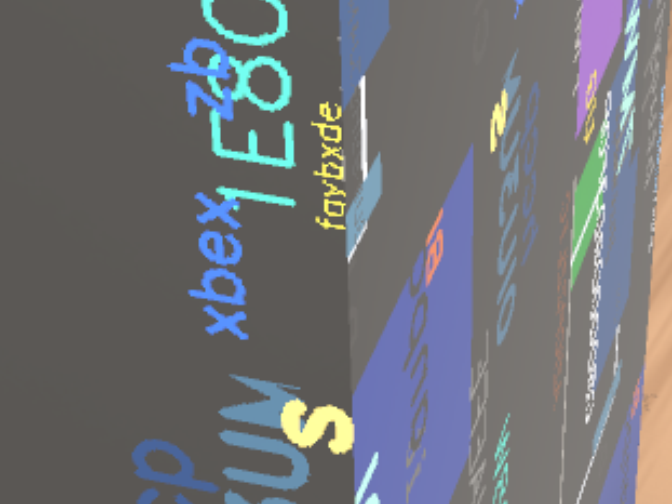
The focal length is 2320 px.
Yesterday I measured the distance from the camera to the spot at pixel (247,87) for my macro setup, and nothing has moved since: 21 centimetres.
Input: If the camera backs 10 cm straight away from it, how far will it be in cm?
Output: 31 cm.
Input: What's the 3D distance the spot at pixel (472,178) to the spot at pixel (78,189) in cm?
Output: 5.8 cm.
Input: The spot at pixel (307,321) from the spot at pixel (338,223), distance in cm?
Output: 1.3 cm.
